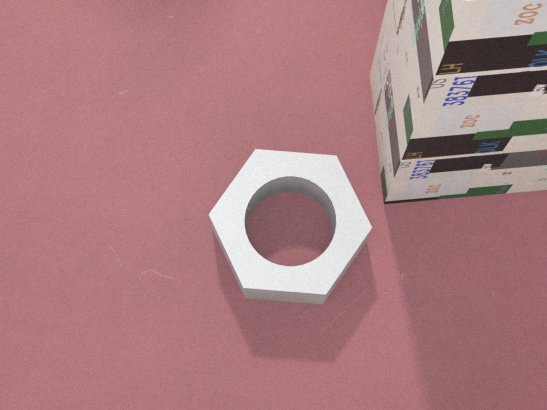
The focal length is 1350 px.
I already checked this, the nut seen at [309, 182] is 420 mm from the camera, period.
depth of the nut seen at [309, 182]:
420 mm
